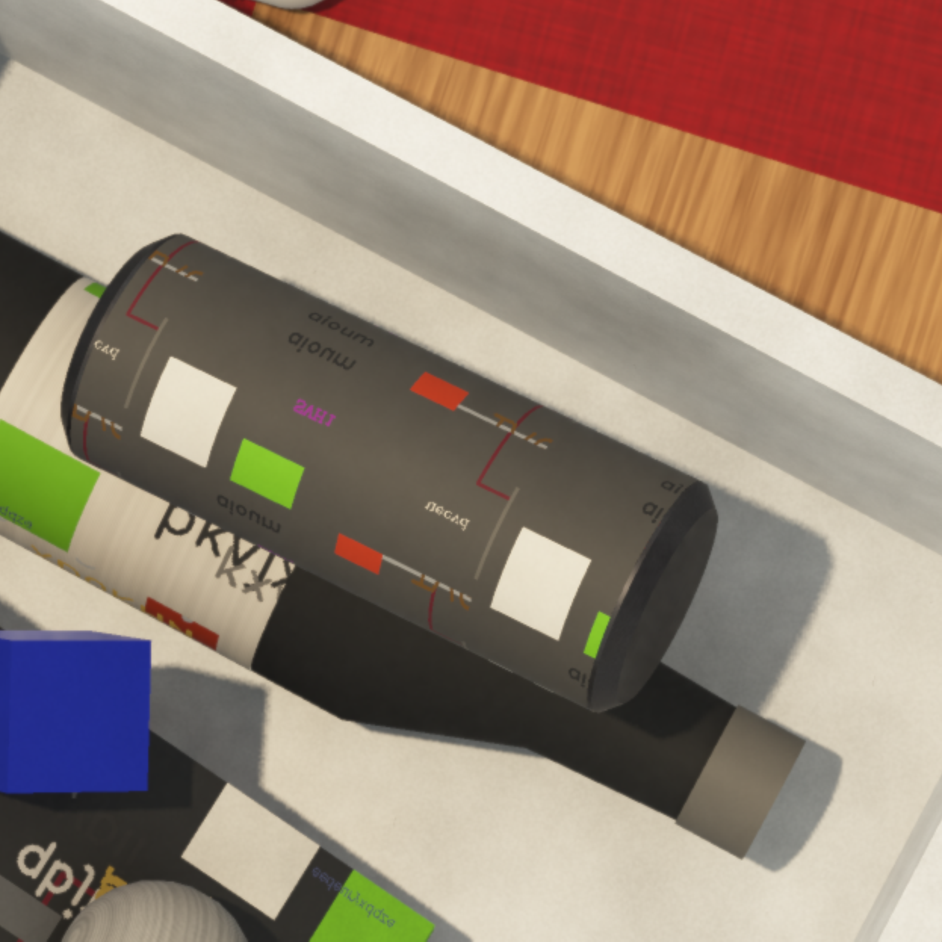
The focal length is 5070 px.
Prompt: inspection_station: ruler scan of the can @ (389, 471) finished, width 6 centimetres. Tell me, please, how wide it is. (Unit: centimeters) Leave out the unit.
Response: 6

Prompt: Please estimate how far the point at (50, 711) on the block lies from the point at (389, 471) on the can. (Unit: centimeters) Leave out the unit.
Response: 9.9

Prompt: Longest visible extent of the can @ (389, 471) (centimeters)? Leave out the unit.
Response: 16.1

